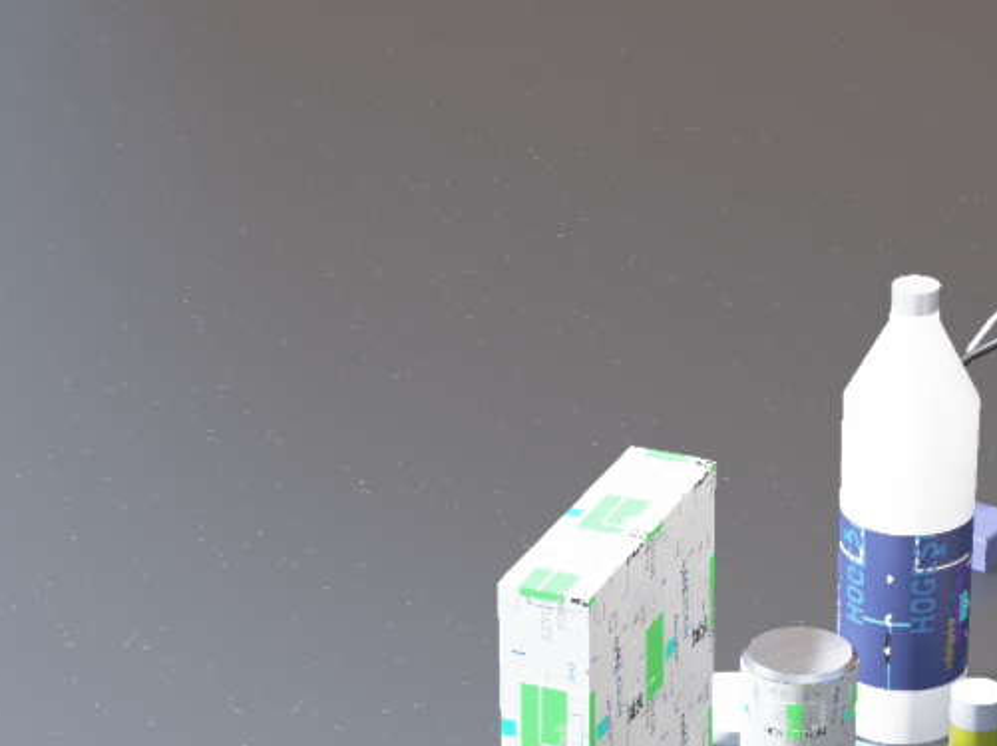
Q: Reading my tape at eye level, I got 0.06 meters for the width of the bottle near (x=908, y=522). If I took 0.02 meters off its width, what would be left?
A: 0.04 meters
